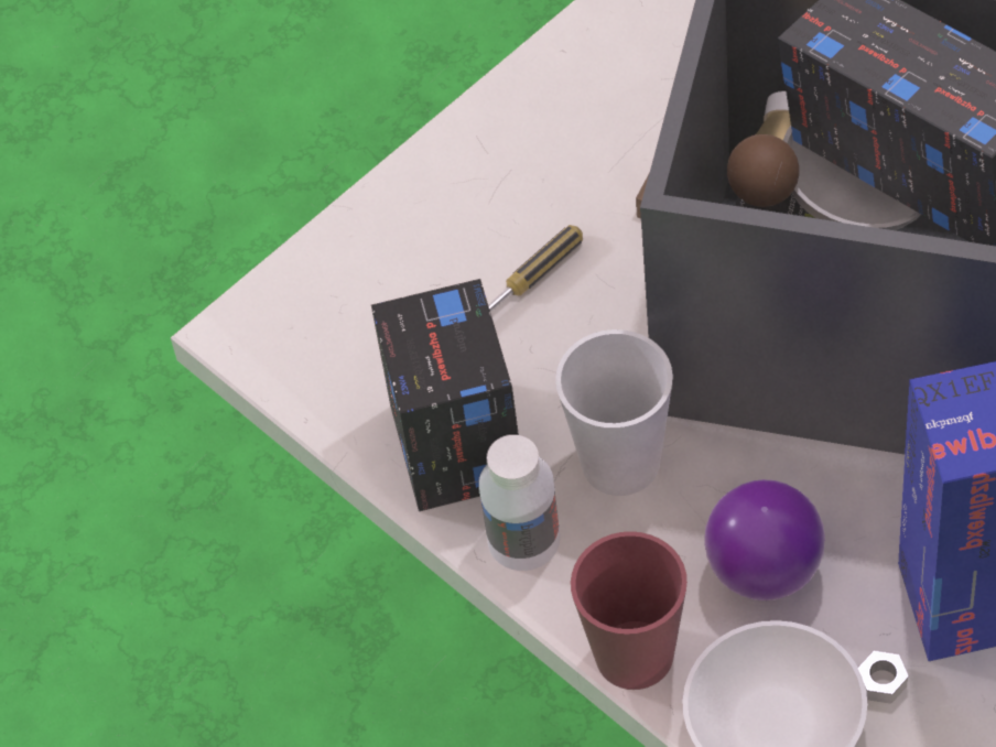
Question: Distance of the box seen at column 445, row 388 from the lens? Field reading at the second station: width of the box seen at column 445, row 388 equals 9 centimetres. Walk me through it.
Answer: Real size = 9.0 cm (your figure)
Edges: (391, 409), (509, 379)
Apparent size = √((509 − 391)² + (409 − 379)²) = 122 px
Focal length ≈ 3140 px
Distance = focal length × real size / apparent size = 3140 × 9.0 / 122 = 231.6 cm
